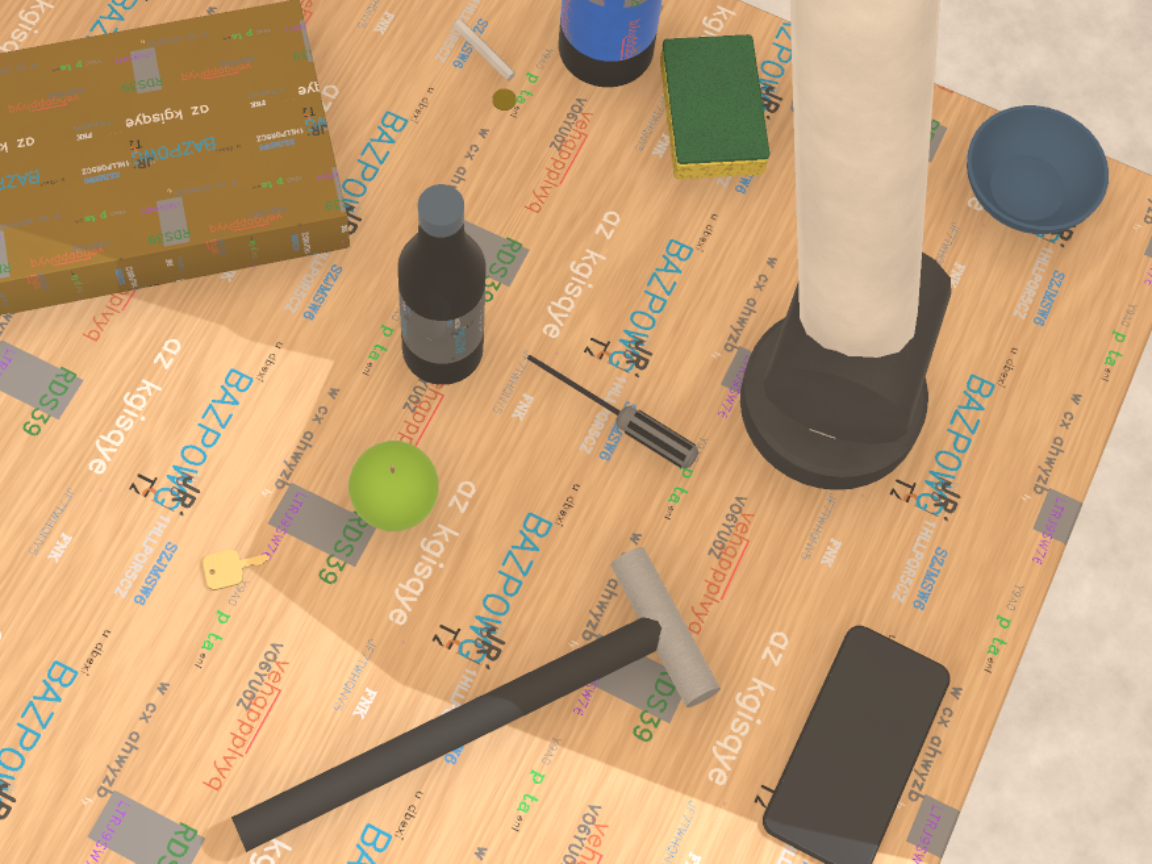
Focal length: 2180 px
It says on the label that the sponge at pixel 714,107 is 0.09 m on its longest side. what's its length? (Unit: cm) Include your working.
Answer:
Real size = 9.0 cm (from the question)
There's nothing to calculate: the length is 9.0 cm.
